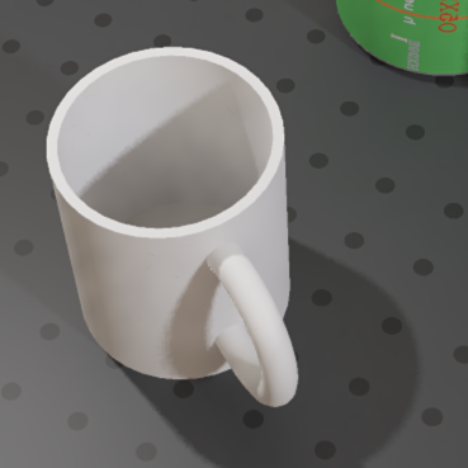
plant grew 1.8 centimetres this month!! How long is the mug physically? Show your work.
Distance: about 51.6 cm
Edge pixels: (159, 49), (179, 378)
Span in the image = sqrt((179 - 159)^2 + (378 - 49)^2) = 330 px
Focal length: about 1730 px
Physical span = distance * span in the image / focal length = 51.6 * 330 / 1730 = 9.8 cm
